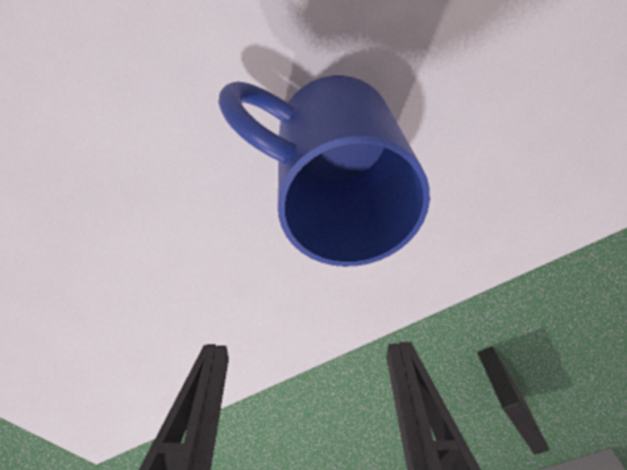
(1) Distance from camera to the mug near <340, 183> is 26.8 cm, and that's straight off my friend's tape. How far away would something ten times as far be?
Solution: That would be 268 cm.
